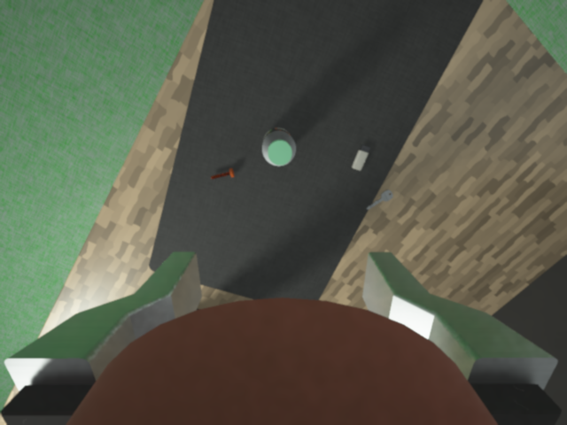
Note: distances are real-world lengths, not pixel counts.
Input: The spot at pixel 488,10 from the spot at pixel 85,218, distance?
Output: about 1548 mm
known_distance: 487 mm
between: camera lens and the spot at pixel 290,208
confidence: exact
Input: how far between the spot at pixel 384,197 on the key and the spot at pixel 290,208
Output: about 176 mm
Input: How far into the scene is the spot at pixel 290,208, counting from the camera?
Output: 487 mm
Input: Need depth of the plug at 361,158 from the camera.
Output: about 448 mm
